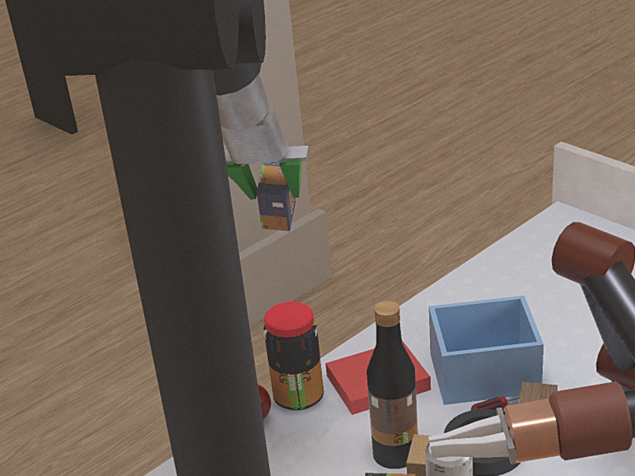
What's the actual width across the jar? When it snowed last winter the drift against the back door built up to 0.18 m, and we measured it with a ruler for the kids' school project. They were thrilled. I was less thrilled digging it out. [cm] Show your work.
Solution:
Distance from the camera ~ 151.0 cm
Edges: (268, 359), (318, 352)
Apparent span = sqrt((318 - 268)**2 + (359 - 352)**2) = 50 px
Focal length ~ 1140 px
Physical span = distance from the camera * apparent span / focal length = 151.0 * 50 / 1140 = 6.6 cm
